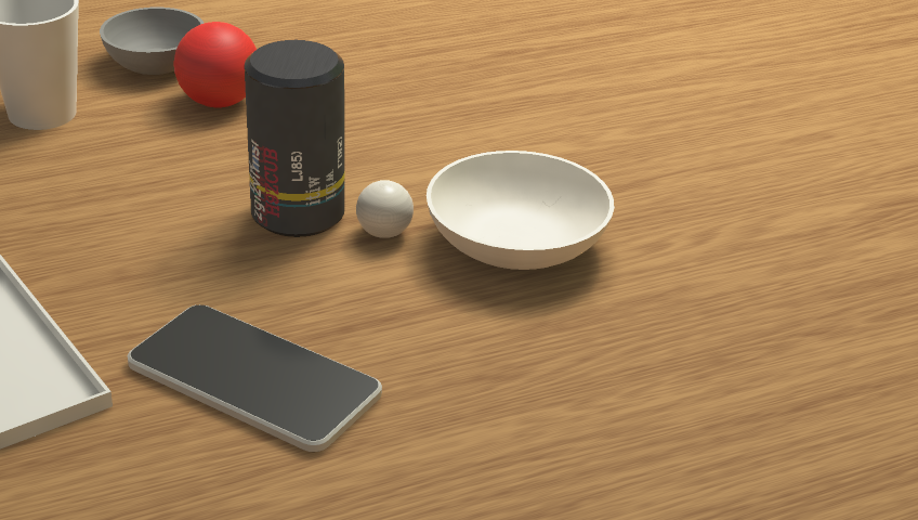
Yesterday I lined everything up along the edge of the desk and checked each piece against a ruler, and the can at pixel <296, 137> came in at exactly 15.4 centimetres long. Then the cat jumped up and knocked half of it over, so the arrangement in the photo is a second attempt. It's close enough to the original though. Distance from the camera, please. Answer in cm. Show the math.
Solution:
Actual size = 15.4 cm (from the question)
Opposite edges: (294, 40), (296, 236)
Apparent size = sqrt((296 - 294)^2 + (236 - 40)^2) = 196 px
Focal length ≈ 1480 px
Distance from the camera = focal length * actual size / apparent size = 1480 * 15.4 / 196 = 116.3 cm
